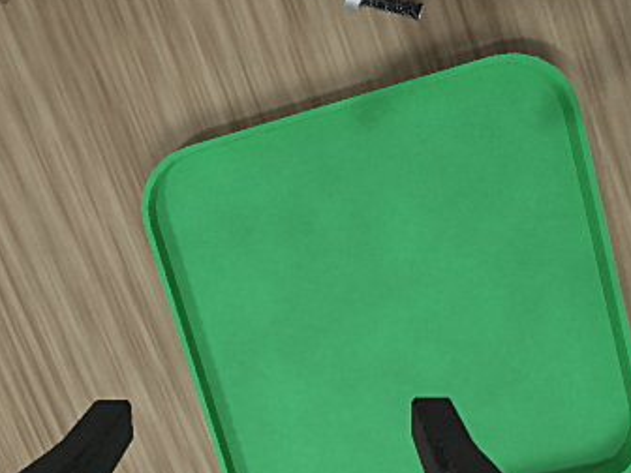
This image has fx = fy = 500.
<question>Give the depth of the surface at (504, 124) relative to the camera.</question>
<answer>The depth is 23.5 centimetres.</answer>
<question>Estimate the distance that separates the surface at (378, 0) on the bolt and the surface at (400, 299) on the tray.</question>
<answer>About 13.9 centimetres.</answer>
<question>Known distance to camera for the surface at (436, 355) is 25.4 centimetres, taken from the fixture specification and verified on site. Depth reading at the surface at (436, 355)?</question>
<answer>25.4 centimetres.</answer>
